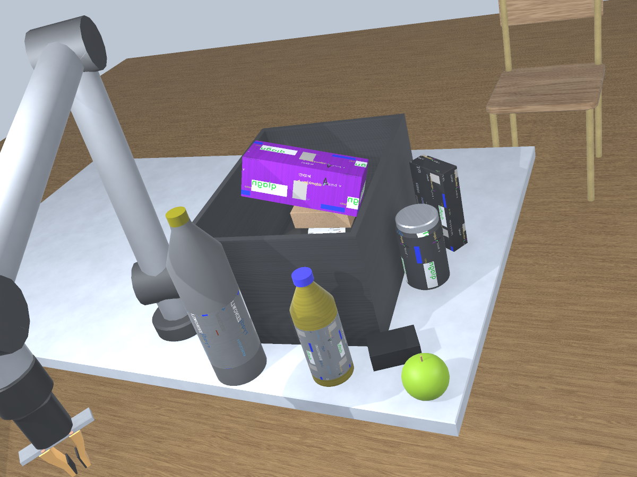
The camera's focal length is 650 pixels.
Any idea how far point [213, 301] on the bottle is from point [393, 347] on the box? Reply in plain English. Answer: Approximately 281 mm.
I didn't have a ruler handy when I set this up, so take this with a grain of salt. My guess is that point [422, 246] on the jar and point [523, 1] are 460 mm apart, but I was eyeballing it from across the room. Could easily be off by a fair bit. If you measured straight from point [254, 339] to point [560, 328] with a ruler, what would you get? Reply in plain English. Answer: Approximately 1522 mm.
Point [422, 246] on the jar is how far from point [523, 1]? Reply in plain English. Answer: approx 2128 mm
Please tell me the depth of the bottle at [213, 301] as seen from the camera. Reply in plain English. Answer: Estimated at 956 mm.
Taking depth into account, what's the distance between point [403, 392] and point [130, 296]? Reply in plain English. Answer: The distance is about 657 mm.
